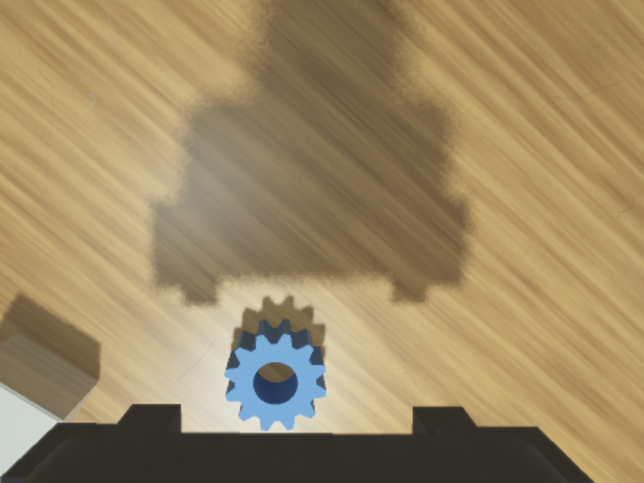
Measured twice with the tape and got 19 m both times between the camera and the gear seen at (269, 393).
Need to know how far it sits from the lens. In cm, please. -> I think there's been a mix-up: it looks like 19 cm, not 19 m.
